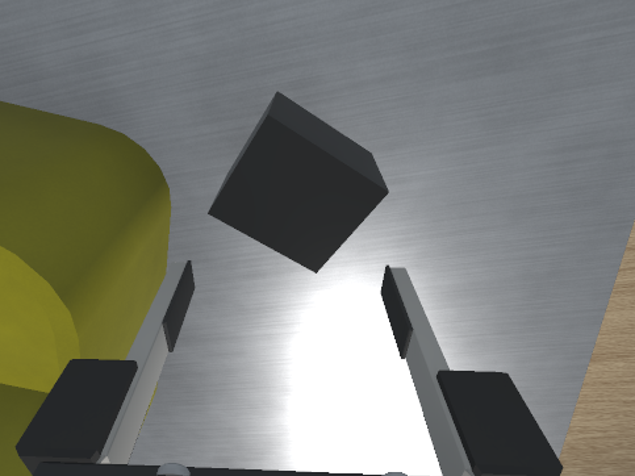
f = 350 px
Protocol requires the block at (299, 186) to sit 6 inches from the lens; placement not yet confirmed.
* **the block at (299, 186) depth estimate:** 5 inches.
